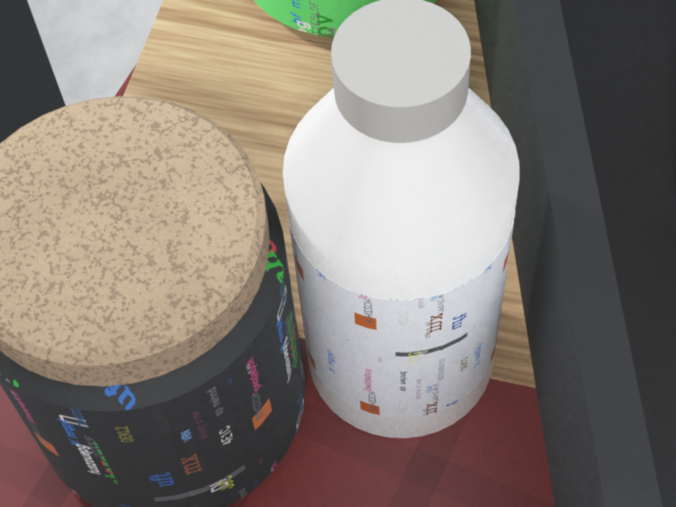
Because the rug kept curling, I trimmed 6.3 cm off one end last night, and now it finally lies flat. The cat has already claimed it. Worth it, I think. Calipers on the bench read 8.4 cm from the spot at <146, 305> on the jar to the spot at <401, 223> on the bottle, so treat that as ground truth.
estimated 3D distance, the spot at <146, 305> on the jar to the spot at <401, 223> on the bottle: 8.4 cm.
